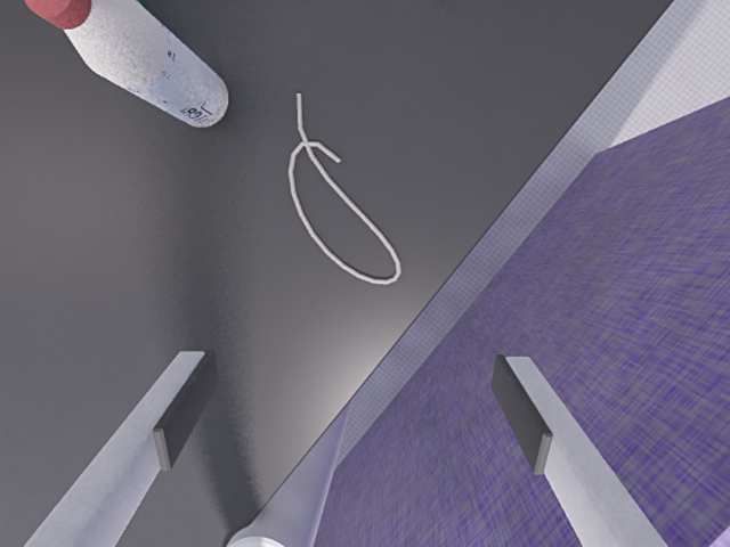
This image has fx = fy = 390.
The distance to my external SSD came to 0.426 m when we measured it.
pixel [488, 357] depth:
0.733 m
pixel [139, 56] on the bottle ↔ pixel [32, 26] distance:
0.244 m
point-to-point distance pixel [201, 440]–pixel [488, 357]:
0.522 m
